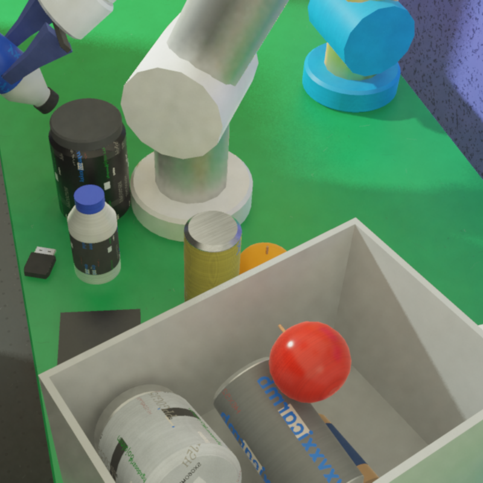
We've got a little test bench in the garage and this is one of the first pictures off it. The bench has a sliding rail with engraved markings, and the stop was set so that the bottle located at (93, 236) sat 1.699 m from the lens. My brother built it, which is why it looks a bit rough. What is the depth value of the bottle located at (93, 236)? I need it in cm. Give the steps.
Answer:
Depth ≈ 169.9 cm (from the question)
So the depth is 169.9 cm.
